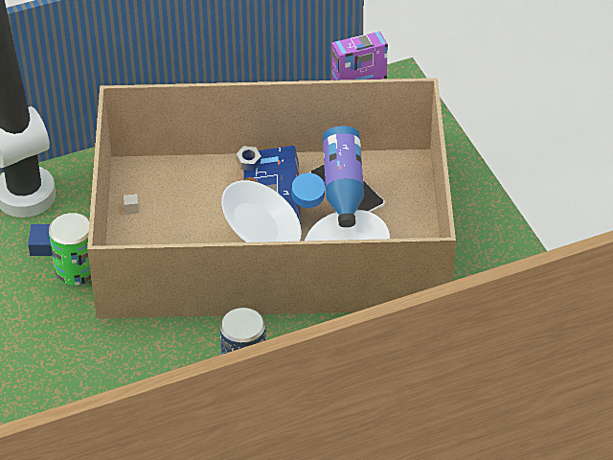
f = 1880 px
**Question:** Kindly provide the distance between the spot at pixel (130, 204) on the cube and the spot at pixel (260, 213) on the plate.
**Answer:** I'd say 0.25 m.

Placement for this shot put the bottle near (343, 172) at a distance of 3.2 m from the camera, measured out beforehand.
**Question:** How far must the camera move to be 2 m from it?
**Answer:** It works out to 1.2 m.

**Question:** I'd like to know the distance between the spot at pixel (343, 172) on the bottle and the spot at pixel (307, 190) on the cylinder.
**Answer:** I get 0.07 m.

